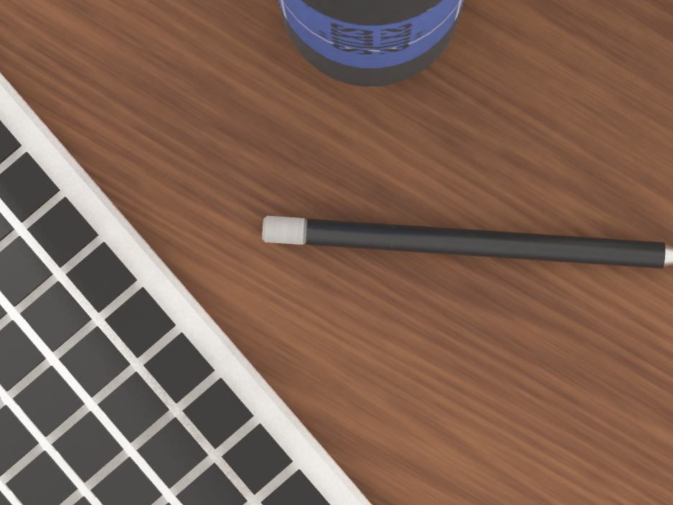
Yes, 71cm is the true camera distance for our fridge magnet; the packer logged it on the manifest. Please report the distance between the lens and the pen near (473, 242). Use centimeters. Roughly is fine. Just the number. 64
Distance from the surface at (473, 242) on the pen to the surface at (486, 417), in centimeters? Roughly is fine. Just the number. 6
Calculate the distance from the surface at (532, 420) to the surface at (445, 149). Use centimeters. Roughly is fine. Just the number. 9
